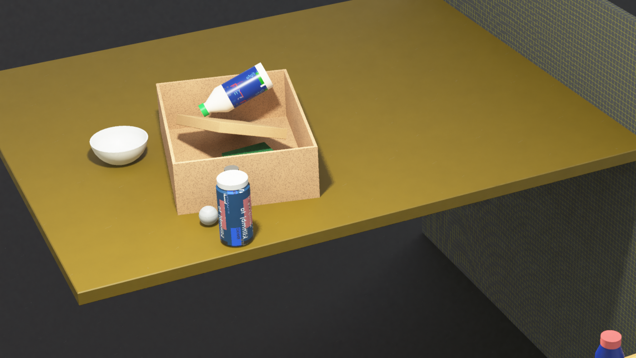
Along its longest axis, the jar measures 0.15 m.
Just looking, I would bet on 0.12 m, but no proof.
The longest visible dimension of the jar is 0.15 m.
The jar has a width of 0.07 m.
